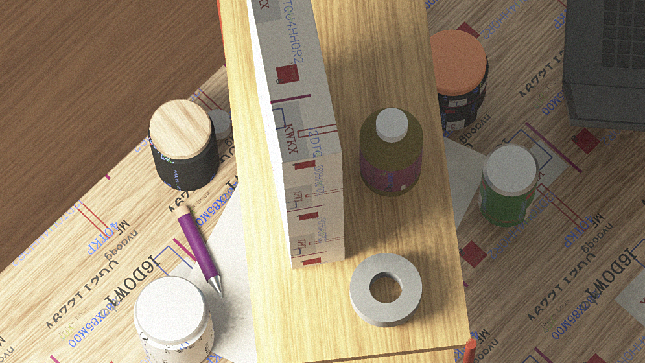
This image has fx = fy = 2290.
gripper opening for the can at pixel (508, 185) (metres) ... 0.06
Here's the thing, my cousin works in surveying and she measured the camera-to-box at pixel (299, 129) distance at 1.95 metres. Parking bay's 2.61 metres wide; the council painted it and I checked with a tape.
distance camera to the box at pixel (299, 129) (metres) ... 1.95
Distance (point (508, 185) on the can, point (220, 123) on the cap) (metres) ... 0.37
